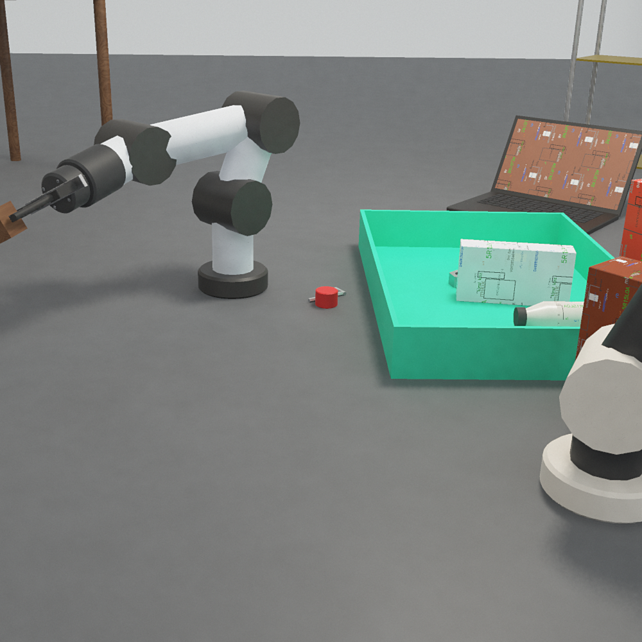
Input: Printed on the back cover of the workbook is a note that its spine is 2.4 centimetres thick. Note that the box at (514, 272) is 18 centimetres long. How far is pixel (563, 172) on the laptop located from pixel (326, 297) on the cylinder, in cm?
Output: 91
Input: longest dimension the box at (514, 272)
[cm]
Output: 18
